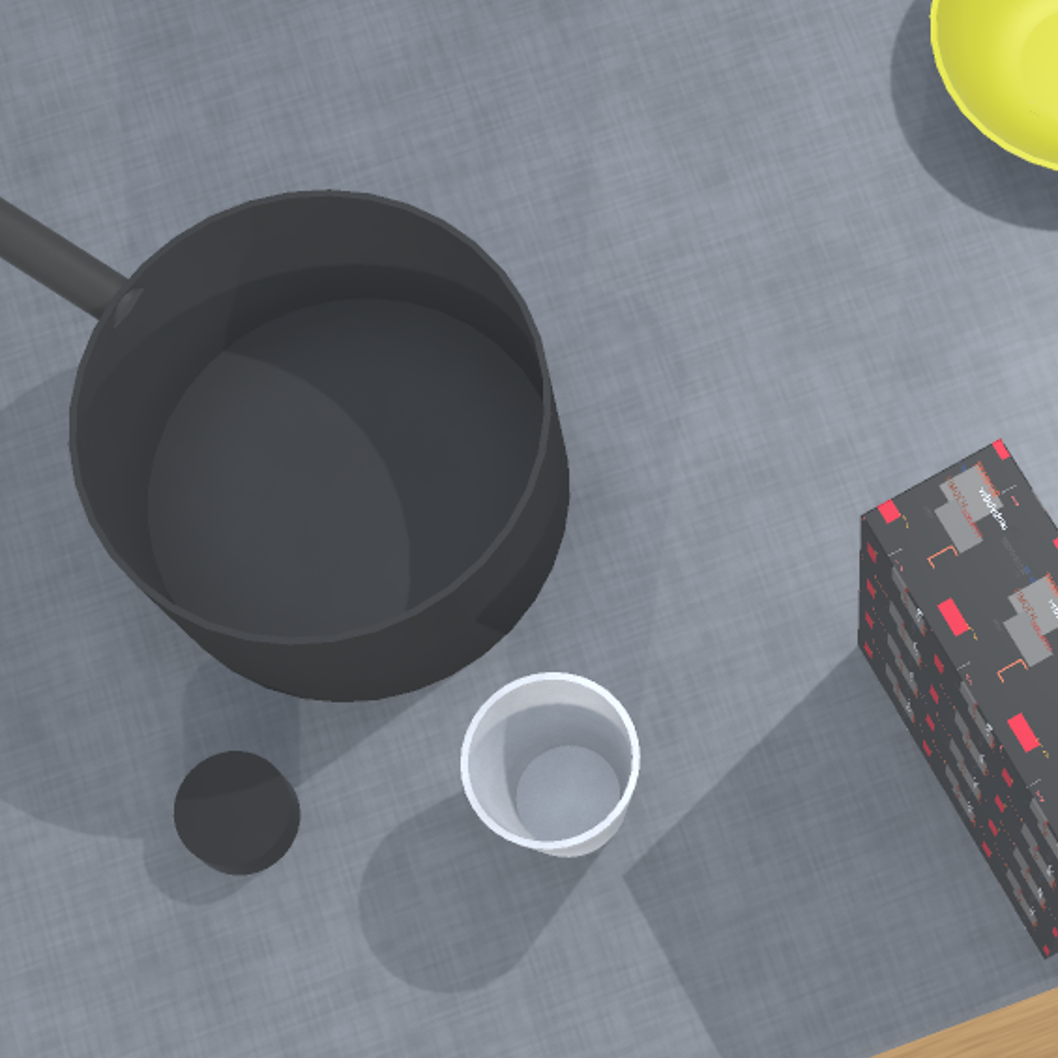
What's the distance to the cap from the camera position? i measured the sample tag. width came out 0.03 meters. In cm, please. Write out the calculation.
Physical size: about 5.4 cm
Edges: (192, 769), (280, 857)
Size in the image = sqrt((280 - 192)^2 + (857 - 769)^2) = 124 px
Focal length: about 2720 px
Depth = focal length * physical size / size in the image = 2720 * 5.4 / 124 = 118.5 cm
